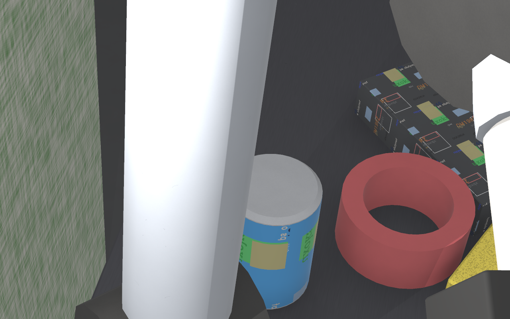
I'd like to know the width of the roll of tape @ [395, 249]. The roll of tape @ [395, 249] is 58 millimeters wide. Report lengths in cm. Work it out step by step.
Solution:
Real size ≈ 5.8 cm (your figure)
So the width is 5.8 cm.
